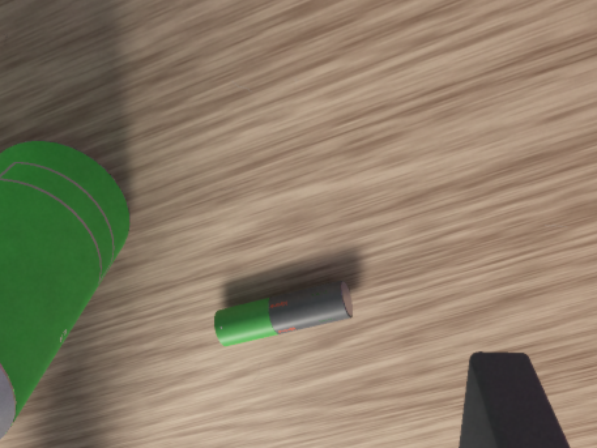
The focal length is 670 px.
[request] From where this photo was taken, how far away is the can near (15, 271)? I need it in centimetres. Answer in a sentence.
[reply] The can near (15, 271) sits 22.8 cm from the camera.
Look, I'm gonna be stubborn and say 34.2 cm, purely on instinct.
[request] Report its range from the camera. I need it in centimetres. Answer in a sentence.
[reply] The camera is separated from the can near (15, 271) by 22.8 cm.
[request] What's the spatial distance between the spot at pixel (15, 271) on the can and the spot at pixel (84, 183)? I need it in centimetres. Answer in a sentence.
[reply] The vector from the spot at pixel (15, 271) on the can to the spot at pixel (84, 183) has a length of 6.3 cm.
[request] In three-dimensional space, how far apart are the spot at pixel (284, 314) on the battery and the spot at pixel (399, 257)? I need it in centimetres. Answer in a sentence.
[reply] Taking depth into account, the spot at pixel (284, 314) on the battery and the spot at pixel (399, 257) are 6 cm apart.
